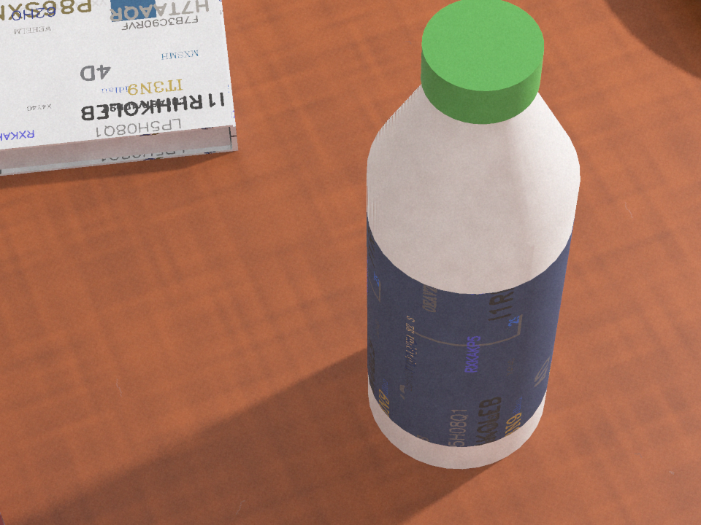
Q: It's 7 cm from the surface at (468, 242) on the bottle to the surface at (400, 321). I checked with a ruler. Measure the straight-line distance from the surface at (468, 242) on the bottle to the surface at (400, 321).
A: Based on your figure, 7 cm.
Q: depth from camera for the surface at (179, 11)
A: The camera is 91 cm from the surface at (179, 11).
